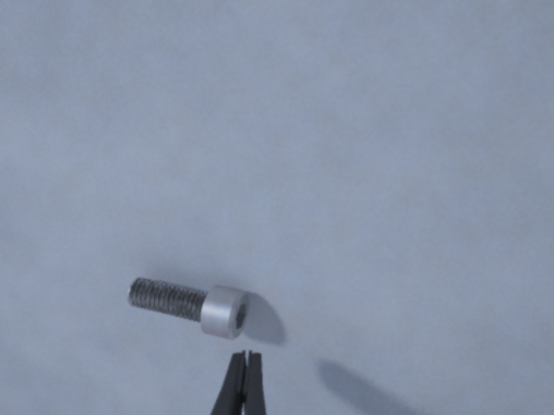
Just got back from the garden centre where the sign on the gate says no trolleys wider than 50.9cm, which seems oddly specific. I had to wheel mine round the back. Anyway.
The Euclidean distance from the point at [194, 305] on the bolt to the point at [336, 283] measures 3.5cm.
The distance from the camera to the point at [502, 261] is 11.2cm.
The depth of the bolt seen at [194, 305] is 13.5cm.
